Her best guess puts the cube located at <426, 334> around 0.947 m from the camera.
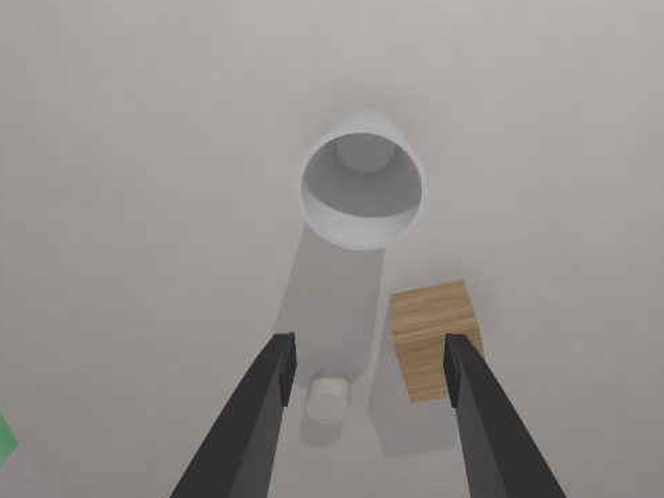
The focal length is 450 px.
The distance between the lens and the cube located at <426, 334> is 0.301 m.
